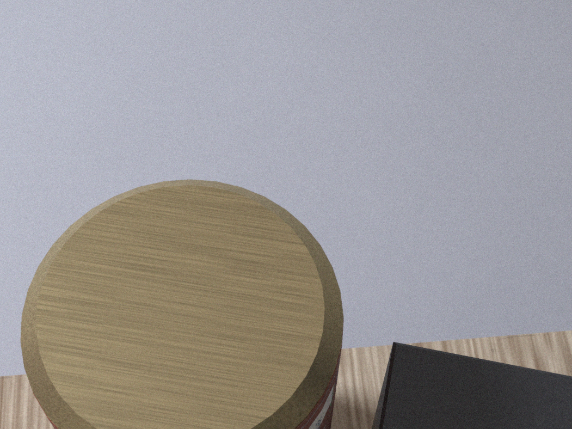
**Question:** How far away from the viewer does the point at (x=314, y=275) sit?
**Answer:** 8 inches

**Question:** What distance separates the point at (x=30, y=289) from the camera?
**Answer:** 8 inches

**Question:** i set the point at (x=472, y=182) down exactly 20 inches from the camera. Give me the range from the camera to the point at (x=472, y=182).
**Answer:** 20 inches

